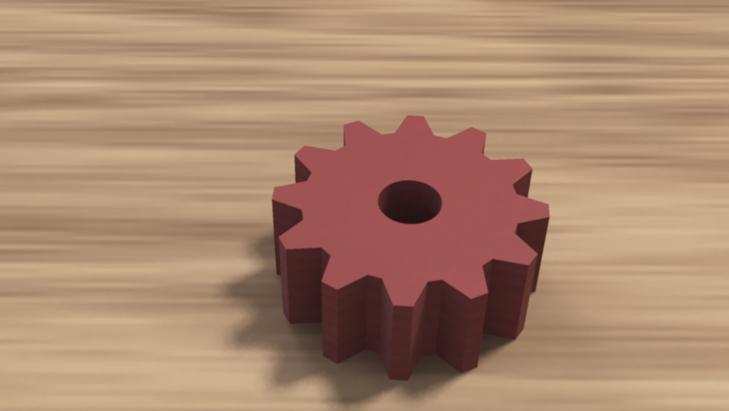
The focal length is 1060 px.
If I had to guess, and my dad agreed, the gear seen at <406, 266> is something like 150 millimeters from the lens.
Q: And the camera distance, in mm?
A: 196
